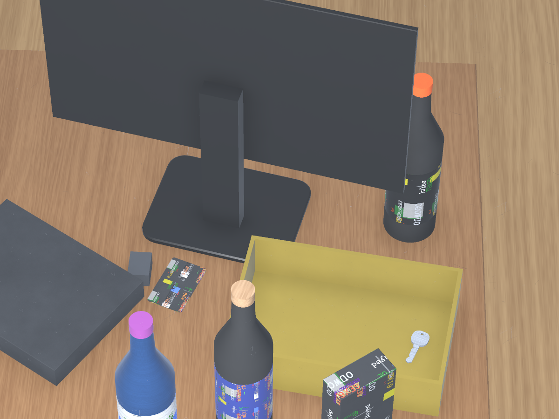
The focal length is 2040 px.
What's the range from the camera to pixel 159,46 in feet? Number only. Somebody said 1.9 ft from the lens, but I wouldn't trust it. 9
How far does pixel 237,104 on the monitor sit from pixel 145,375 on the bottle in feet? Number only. 1.4
